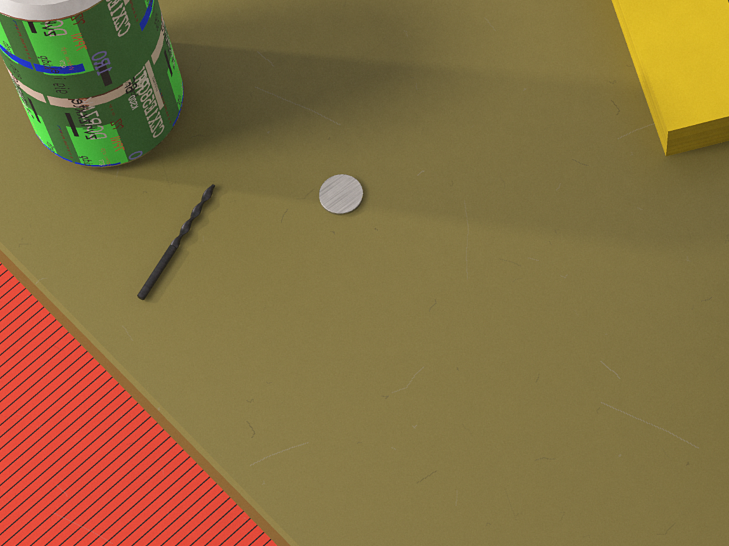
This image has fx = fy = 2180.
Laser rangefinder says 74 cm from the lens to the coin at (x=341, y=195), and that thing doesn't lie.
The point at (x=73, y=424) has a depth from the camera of 155.2 cm.
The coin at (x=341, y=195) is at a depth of 74 cm.
